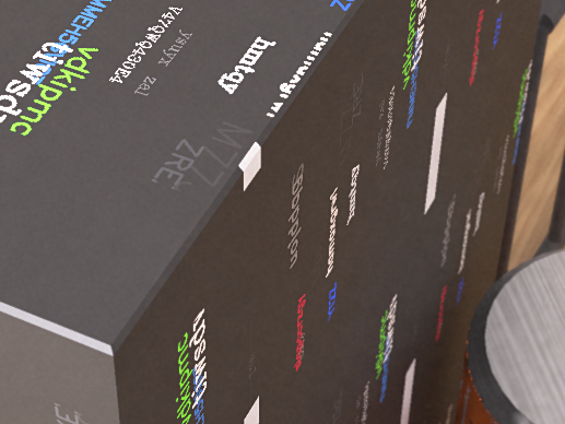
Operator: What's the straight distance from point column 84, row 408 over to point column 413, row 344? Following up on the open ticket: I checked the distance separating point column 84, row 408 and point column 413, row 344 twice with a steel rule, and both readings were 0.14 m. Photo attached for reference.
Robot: That's given as 0.14 m.
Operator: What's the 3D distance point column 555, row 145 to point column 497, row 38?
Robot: I get 0.199 m.
